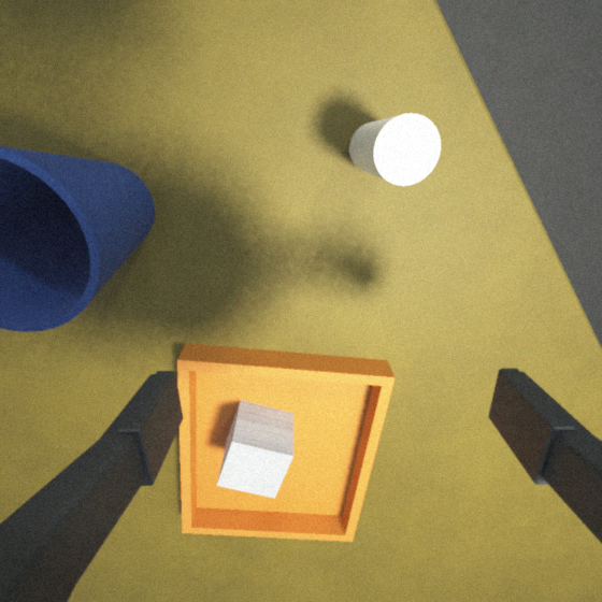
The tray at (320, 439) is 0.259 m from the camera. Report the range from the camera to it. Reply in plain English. 0.259 m, going by the figure you gave.
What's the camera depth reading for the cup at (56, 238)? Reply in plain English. 0.176 m.
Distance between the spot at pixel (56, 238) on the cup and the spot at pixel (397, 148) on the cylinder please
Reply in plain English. 0.161 m
